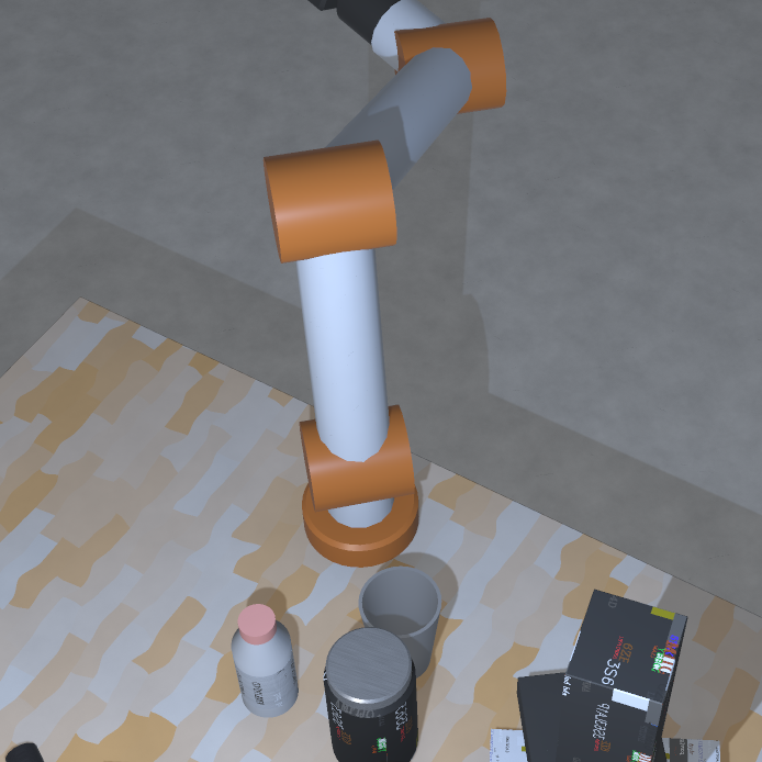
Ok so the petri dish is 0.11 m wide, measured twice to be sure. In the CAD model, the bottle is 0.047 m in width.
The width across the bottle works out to 0.047 m.
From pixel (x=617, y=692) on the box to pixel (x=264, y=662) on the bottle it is 0.35 m.
